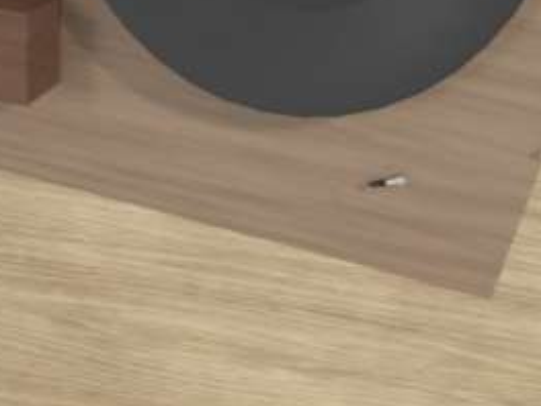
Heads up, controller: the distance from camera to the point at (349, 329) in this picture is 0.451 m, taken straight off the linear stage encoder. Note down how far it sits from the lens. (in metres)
0.451 m
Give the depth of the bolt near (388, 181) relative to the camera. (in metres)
0.404 m
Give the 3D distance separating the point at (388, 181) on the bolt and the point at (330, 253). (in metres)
0.054 m
